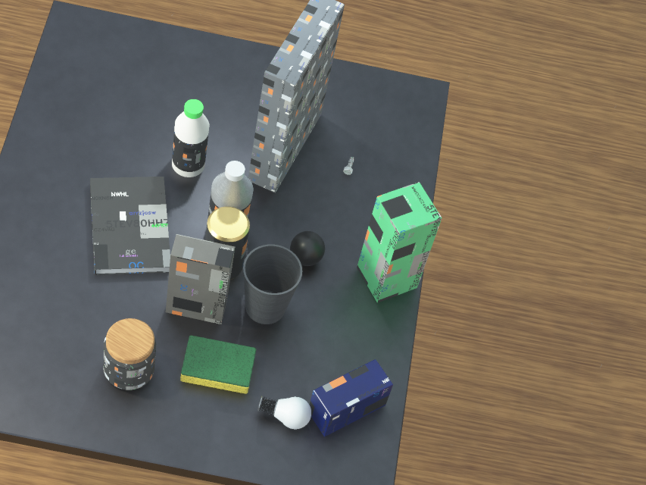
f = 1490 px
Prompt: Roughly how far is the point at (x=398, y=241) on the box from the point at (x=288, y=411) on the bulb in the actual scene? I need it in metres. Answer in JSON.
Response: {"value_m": 0.3}

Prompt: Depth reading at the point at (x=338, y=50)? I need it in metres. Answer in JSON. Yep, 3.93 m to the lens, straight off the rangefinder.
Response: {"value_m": 3.93}

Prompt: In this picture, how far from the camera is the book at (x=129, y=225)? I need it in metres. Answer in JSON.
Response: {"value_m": 2.55}

